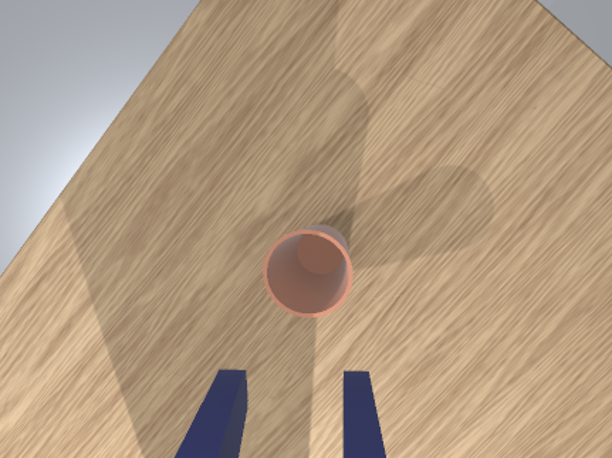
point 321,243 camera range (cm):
47.1
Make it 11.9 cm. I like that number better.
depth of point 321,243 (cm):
47.1
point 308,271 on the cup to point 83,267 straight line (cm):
20.7
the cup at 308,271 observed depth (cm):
47.6
